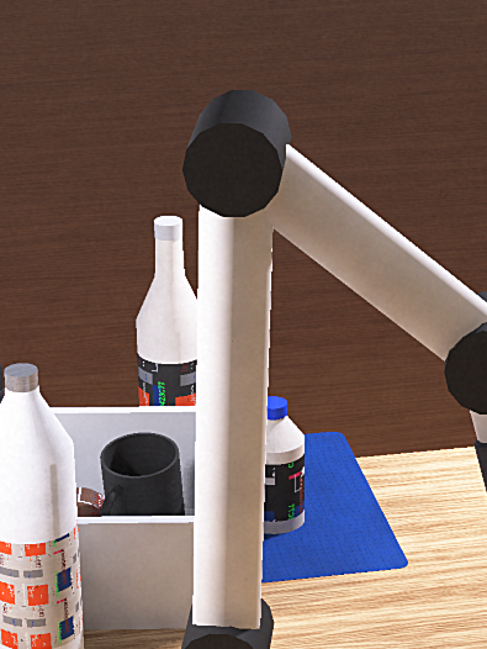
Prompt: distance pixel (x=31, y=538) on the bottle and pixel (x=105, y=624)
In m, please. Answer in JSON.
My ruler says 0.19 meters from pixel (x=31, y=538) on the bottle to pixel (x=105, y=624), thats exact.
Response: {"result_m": 0.19}

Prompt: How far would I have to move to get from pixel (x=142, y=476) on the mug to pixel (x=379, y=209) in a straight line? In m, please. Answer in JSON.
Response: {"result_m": 2.77}

